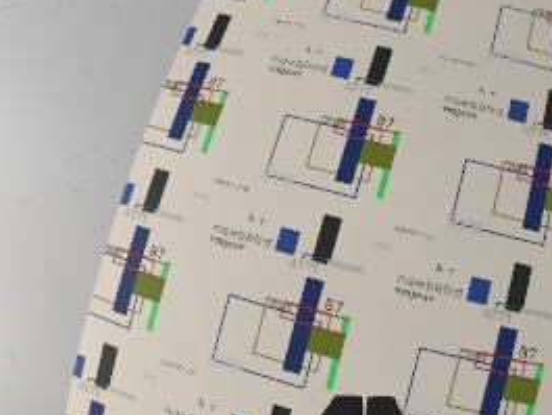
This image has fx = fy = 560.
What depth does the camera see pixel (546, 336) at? 158mm.
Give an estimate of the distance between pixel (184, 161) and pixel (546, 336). 137mm.
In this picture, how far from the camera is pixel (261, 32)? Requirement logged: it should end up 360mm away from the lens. 203mm.
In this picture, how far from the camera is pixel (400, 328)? 169mm.
